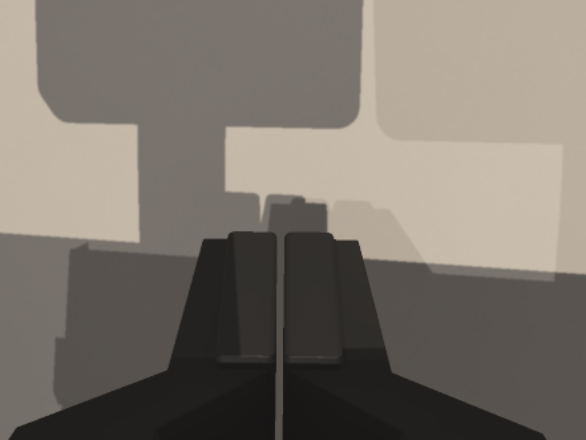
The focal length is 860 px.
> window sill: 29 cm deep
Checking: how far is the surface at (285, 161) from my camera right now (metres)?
0.145
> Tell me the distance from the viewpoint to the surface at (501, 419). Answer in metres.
0.088
